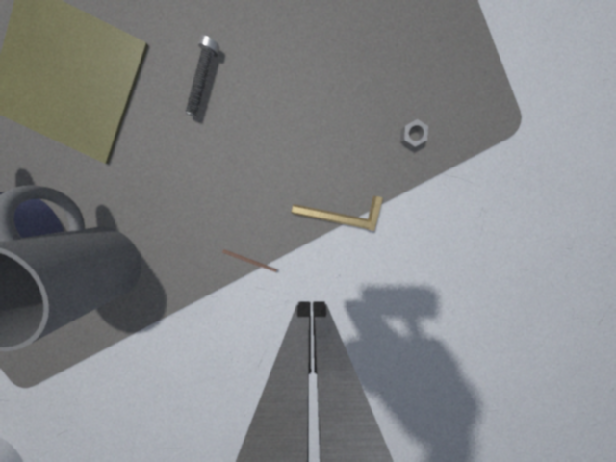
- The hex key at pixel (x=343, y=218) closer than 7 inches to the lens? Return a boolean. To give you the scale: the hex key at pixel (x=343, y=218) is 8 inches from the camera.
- False
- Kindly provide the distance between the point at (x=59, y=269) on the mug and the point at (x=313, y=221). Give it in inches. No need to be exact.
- ~7 inches
